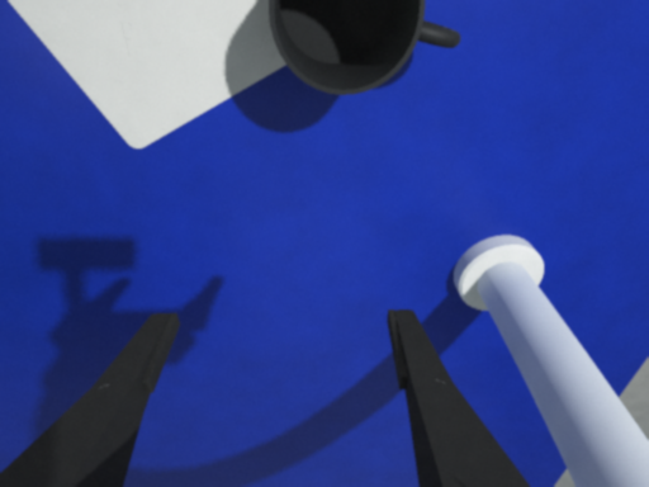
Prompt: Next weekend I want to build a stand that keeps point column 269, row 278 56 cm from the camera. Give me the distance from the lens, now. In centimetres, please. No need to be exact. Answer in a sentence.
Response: It's 43 cm away.

